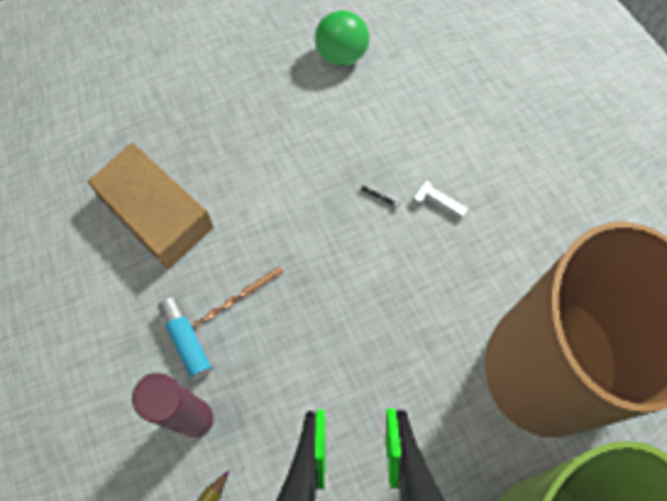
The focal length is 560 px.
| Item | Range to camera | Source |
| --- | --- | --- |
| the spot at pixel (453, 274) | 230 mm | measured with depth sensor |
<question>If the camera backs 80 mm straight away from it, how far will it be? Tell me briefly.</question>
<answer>Going by the figure you gave, it's 310 mm.</answer>
